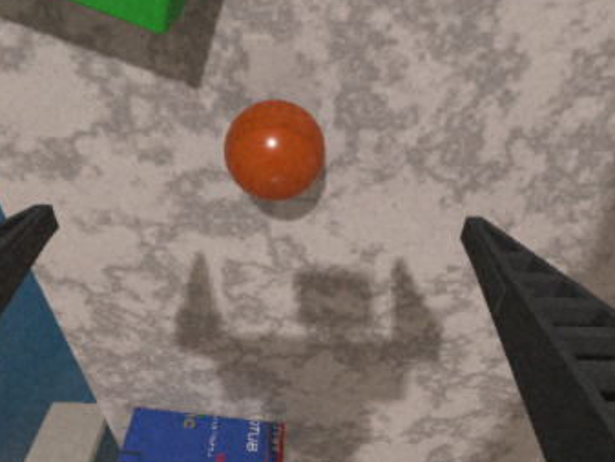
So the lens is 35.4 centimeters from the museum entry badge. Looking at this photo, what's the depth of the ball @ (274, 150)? 16.5 centimeters
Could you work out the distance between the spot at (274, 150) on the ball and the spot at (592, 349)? 11.8 centimeters
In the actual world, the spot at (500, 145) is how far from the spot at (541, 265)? 13.4 centimeters
